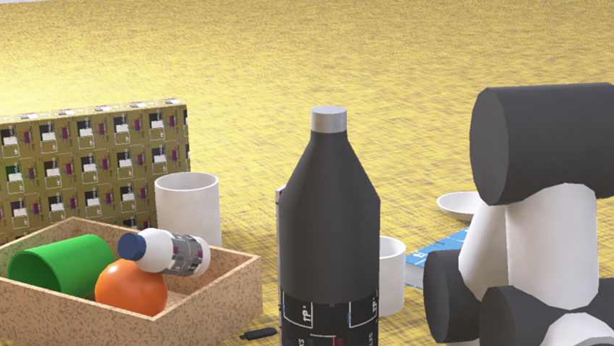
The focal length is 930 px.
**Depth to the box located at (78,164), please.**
129.2 centimetres

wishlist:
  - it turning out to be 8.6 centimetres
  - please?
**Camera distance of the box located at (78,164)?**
129.2 centimetres

